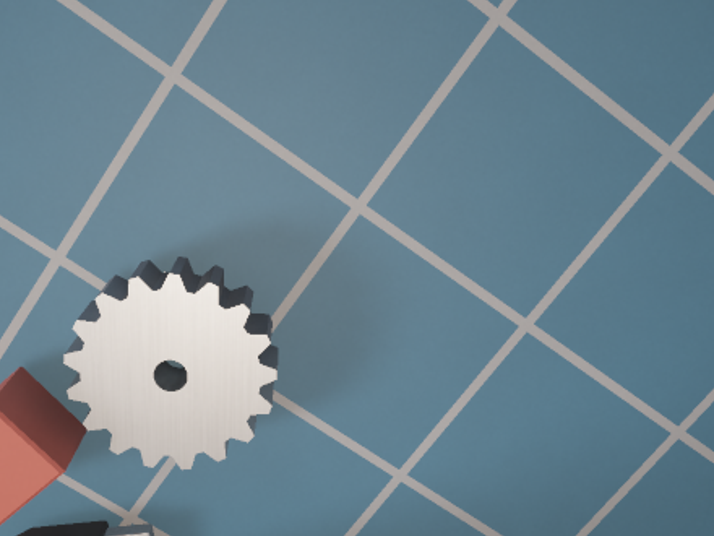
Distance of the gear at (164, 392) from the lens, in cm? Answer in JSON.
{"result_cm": 19}
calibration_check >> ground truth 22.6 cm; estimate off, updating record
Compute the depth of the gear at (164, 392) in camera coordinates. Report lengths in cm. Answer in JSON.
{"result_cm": 22.6}
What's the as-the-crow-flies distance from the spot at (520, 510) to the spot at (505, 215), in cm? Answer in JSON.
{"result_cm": 9.5}
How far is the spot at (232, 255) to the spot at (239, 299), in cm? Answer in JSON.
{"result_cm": 1.5}
